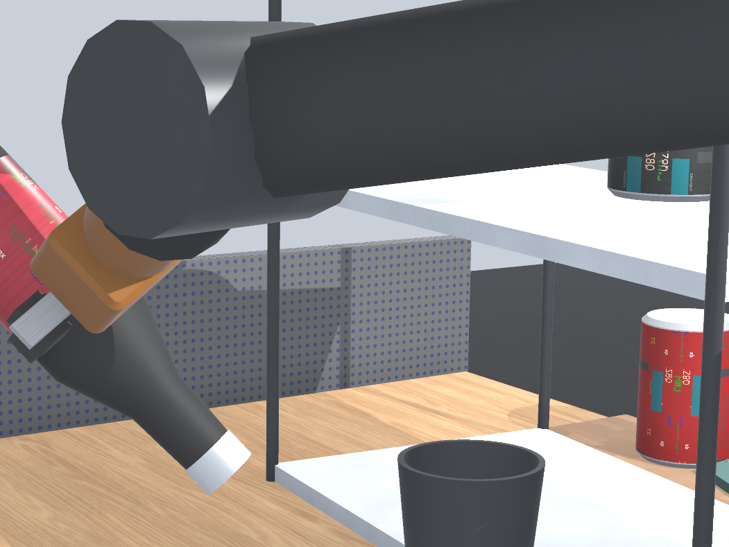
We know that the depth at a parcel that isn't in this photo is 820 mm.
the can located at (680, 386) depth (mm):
1167
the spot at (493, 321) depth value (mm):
5535
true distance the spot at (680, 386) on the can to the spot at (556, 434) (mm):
111
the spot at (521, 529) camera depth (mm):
781
